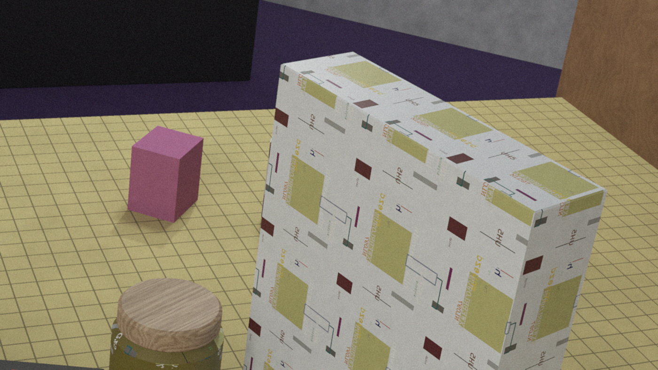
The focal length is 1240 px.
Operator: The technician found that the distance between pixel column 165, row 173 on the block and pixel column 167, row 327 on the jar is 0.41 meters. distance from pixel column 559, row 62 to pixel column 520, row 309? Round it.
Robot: Straight line: 4.14 meters.
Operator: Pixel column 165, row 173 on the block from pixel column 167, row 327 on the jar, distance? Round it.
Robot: 0.41 meters, as you mentioned.
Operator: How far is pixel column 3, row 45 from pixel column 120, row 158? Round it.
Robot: Straight line: 2.62 meters.
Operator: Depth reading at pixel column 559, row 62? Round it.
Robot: The depth is 4.69 meters.
